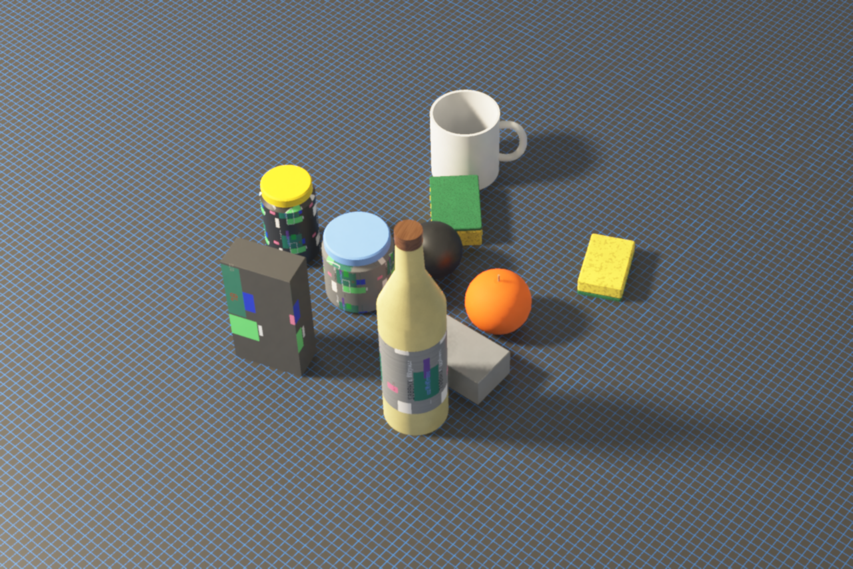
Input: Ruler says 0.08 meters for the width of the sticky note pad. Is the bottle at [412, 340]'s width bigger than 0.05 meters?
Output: yep
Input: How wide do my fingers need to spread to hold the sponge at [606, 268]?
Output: roughly 0.06 meters
